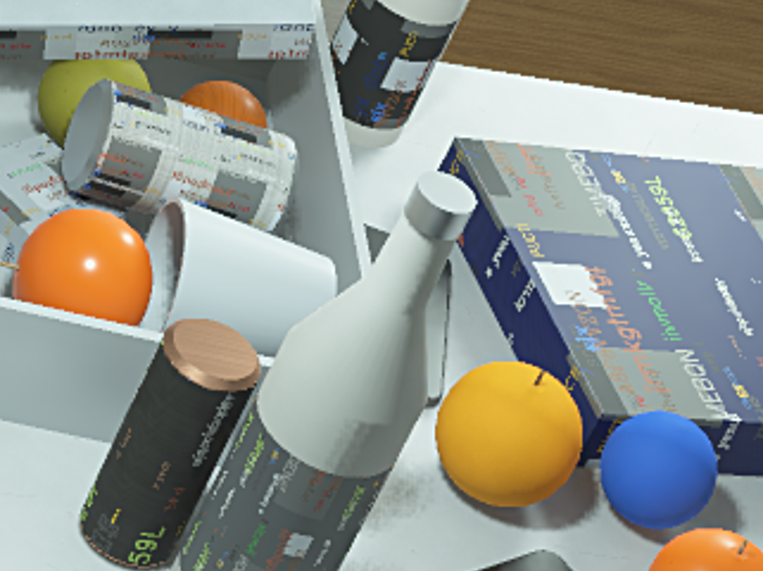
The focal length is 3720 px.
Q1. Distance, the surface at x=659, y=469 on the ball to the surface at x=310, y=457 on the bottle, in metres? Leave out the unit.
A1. 0.34

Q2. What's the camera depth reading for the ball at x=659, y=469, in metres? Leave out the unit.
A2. 2.08

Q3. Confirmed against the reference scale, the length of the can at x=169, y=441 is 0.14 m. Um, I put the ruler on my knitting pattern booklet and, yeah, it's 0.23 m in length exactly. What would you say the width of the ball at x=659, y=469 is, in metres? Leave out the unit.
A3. 0.07

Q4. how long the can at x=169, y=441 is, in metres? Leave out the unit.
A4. 0.14

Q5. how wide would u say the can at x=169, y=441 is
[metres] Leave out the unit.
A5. 0.05

